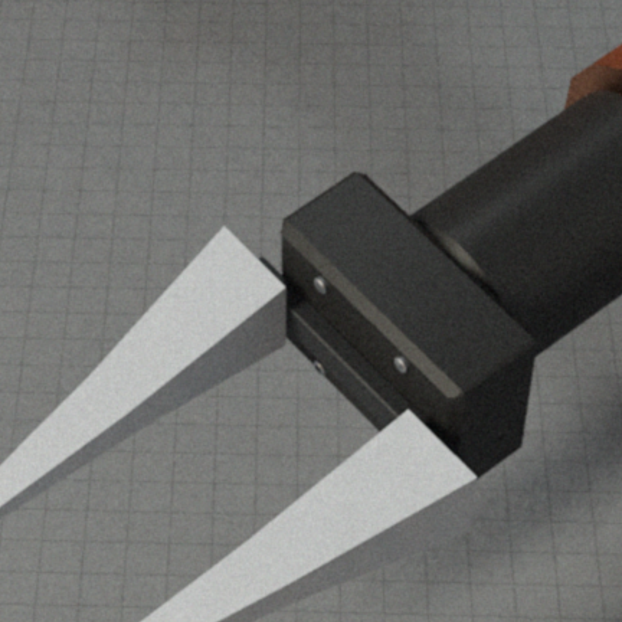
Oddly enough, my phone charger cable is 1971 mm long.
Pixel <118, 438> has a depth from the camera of 679 mm.
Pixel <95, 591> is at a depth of 787 mm.
